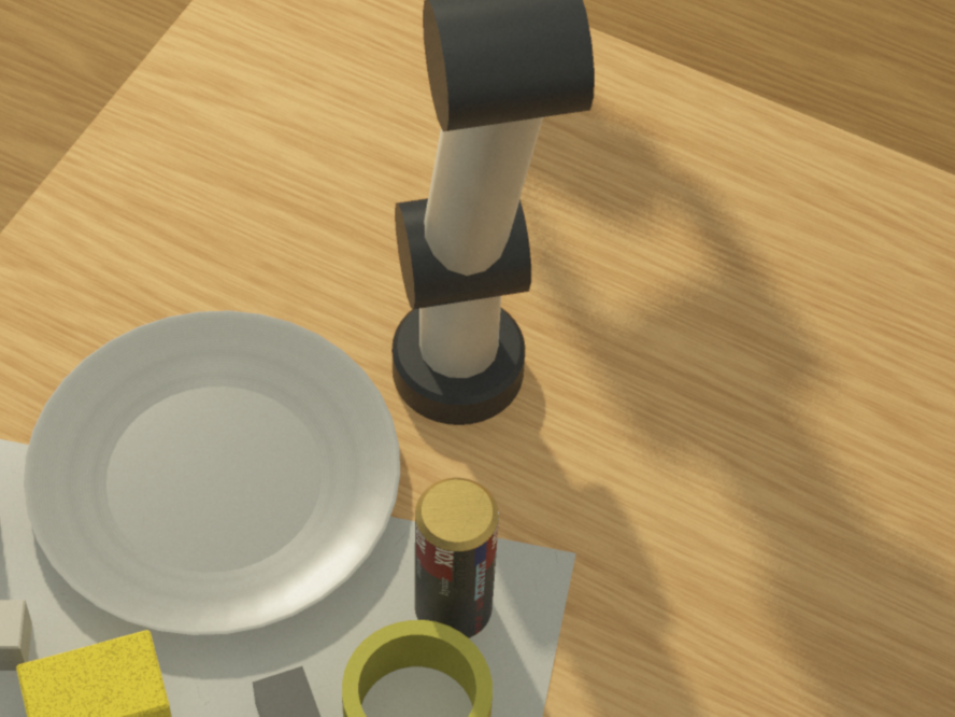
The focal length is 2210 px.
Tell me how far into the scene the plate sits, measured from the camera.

1.56 m

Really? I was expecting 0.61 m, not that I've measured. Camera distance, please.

1.56 m

